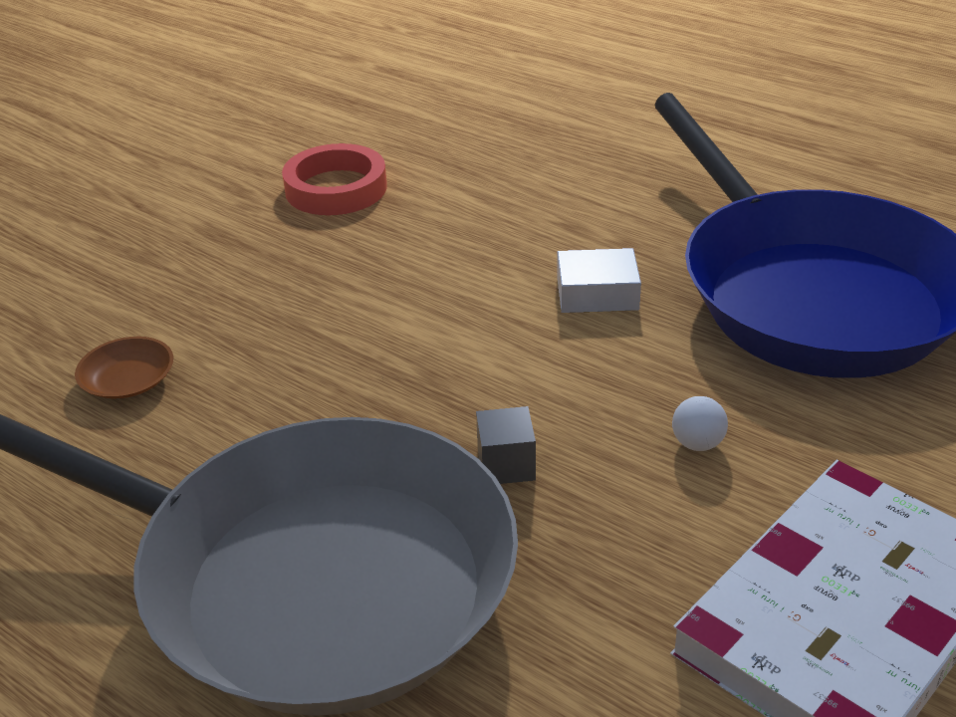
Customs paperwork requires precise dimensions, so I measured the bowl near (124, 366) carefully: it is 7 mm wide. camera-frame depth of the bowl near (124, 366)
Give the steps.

7 mm can't be right, so I'll go by the picture.
Real size ≈ 7.4 cm
Edge pixels: (77, 367), (170, 367)
Apparent size = 170 - 77 = 93 px
Focal length ≈ 1170 px
Depth = focal length * real size / apparent size = 1170 * 7.4 / 93 = 93.1 cm
